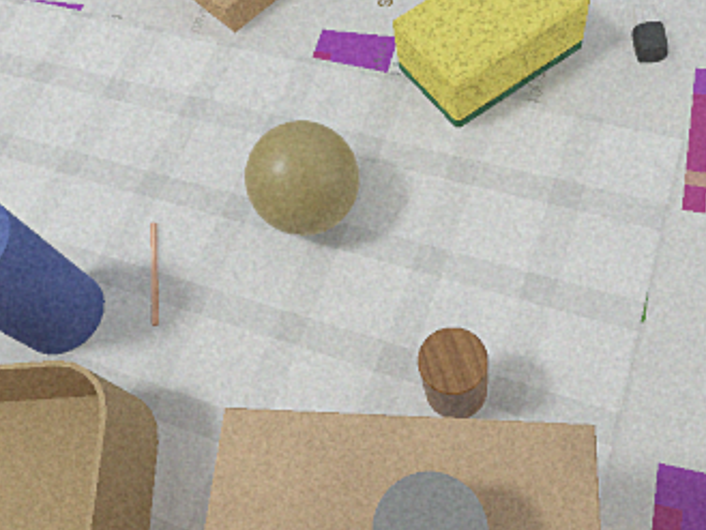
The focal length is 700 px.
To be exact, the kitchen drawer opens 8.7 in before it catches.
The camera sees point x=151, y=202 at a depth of 15.5 in.
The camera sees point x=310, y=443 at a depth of 8.7 in.
